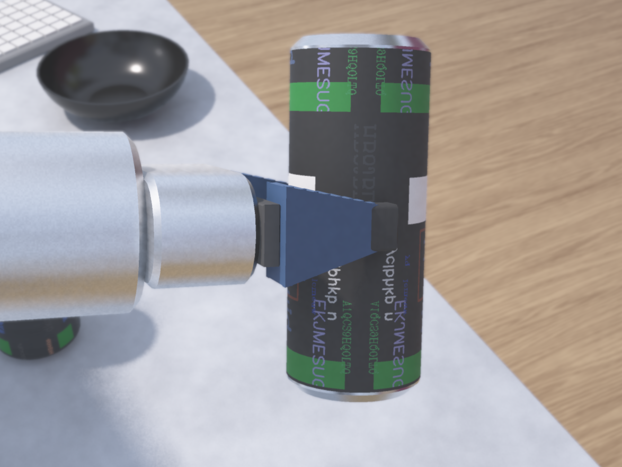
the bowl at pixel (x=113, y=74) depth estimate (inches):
39.5
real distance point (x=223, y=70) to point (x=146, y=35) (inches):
3.7
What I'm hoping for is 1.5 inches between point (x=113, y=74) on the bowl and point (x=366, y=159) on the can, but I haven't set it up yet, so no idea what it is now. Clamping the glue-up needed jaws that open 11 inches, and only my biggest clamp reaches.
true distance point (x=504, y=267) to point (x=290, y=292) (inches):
66.9
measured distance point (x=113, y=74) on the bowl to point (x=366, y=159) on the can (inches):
29.3
